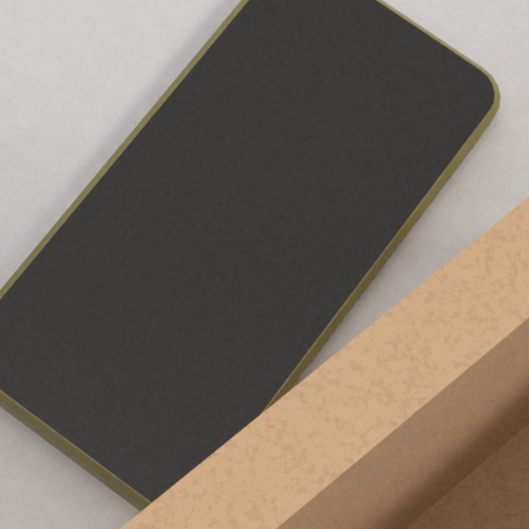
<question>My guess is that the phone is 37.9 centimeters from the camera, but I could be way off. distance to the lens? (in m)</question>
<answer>About 0.505 m</answer>
